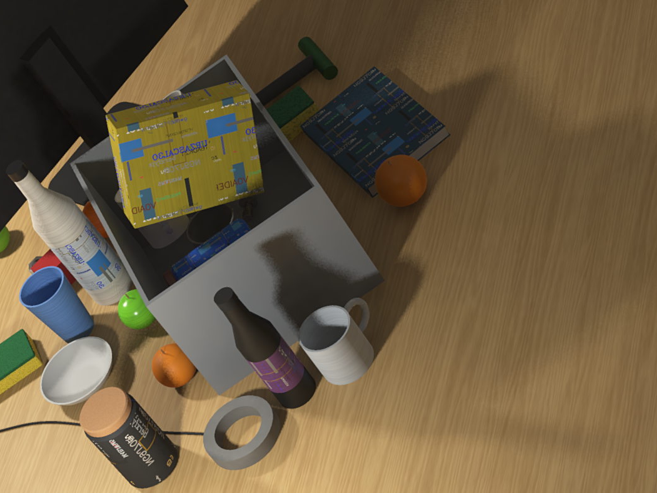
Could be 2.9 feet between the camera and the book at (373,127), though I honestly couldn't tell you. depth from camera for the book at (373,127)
Estimated at 10.2 feet.
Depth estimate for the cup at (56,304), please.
Looks like 10 feet.
